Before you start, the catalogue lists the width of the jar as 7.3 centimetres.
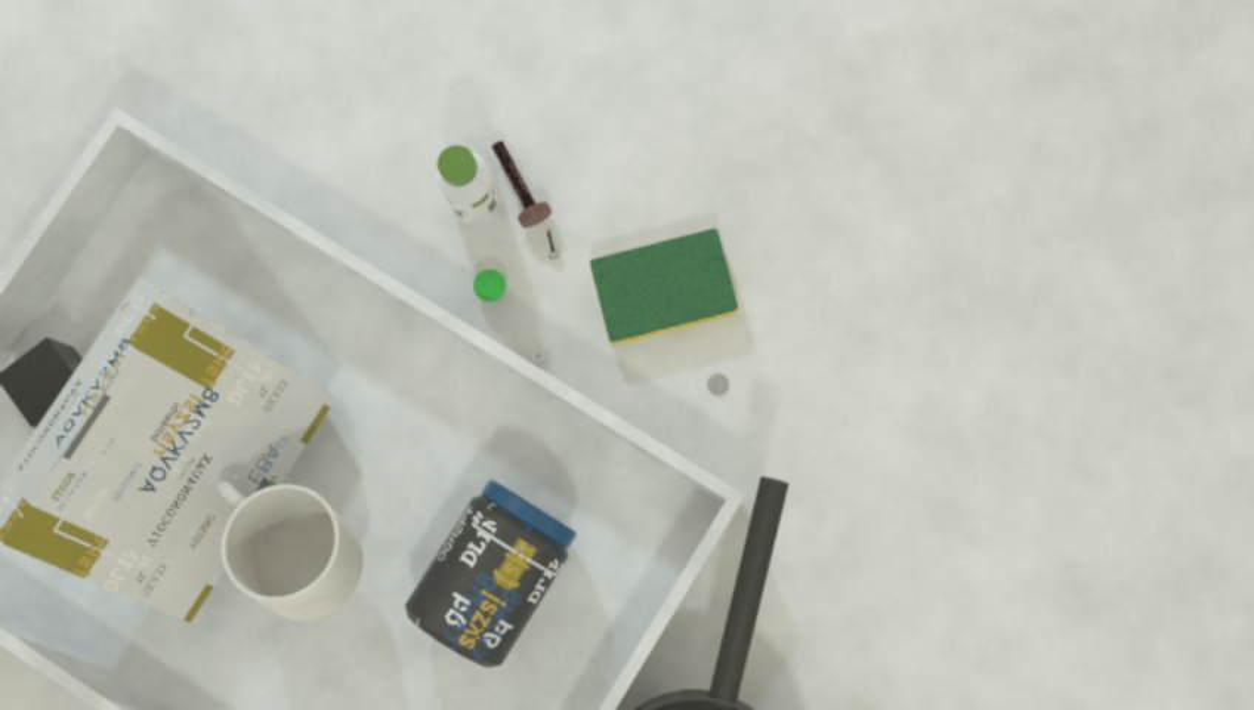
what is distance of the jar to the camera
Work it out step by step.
True size = 7.3 cm (given)
Endpoints: (443, 546), (538, 606)
Size in the image = √((538 − 443)² + (606 − 546)²) = 112 px
Focal length ≈ 1400 px
Depth = focal length × true size ÷ size in the image = 1400 × 7.3 ÷ 112 = 91.2 cm
